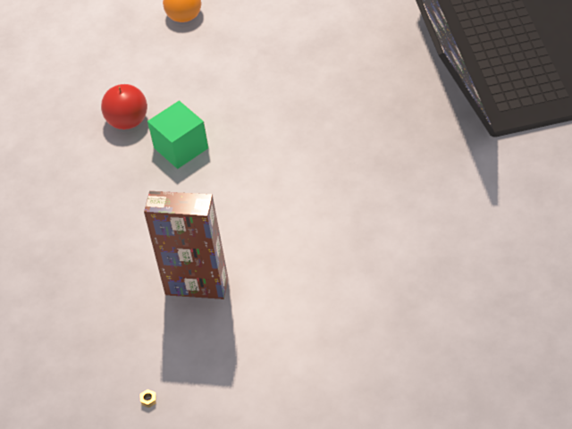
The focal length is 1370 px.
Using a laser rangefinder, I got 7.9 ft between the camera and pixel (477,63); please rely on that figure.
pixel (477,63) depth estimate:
7.9 ft
